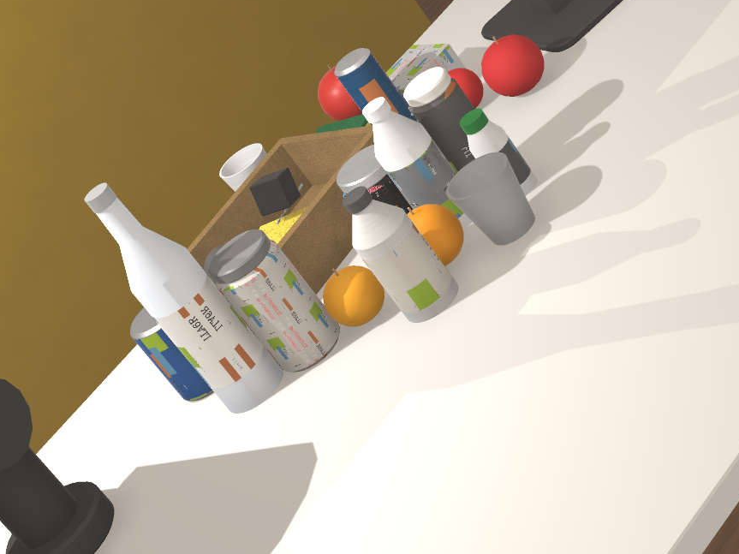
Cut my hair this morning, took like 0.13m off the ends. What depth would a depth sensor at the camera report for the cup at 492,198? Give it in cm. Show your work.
Real size ~ 6.6 cm
Edges: (472, 221), (516, 178)
Size in the image = sqrt((516 - 472)**2 + (221 - 178)**2) = 62 px
Focal length ~ 1930 px
Depth = focal length * real size / size in the image = 1930 * 6.6 / 62 = 205.5 cm
